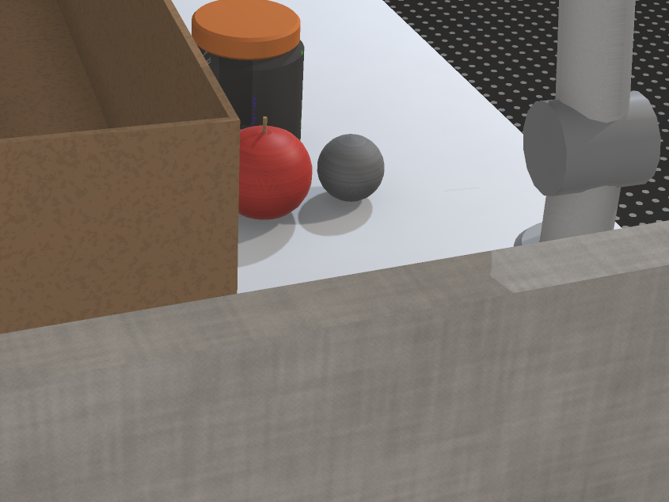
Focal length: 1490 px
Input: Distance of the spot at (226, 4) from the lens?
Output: about 0.968 m
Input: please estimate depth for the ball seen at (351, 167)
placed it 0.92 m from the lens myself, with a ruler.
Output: 0.92 m
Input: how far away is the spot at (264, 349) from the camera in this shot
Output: about 0.348 m
